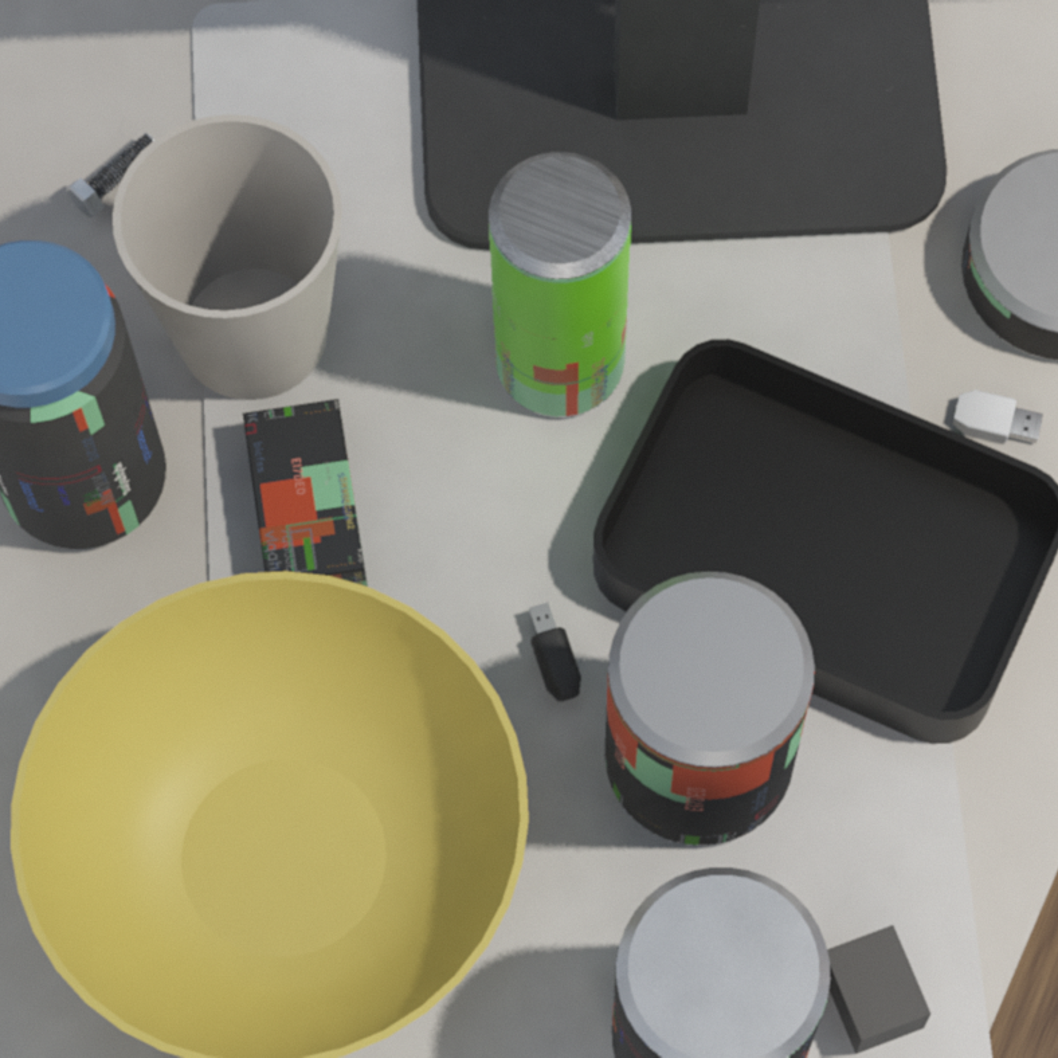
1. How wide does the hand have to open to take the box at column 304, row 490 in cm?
3.9
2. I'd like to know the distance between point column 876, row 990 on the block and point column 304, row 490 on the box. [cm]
29.8
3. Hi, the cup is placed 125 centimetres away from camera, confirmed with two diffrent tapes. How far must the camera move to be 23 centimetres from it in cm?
102
